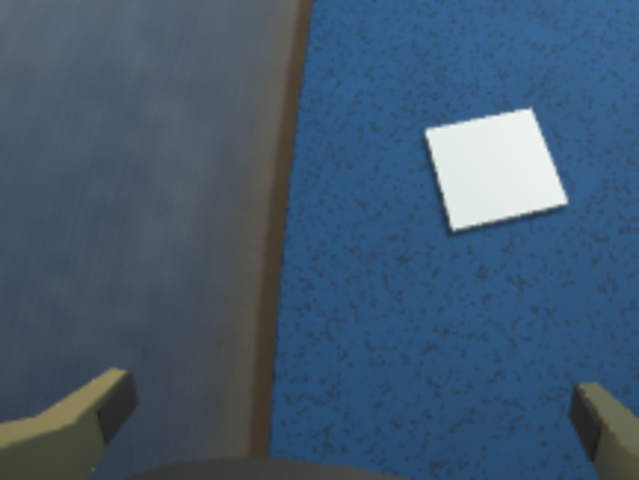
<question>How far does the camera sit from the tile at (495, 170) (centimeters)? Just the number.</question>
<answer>34.1</answer>
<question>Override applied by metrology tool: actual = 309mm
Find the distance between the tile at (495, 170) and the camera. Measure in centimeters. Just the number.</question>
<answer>30.9</answer>
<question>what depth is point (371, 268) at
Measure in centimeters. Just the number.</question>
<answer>30.6</answer>
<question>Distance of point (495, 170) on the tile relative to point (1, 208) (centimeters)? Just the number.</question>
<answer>25.9</answer>
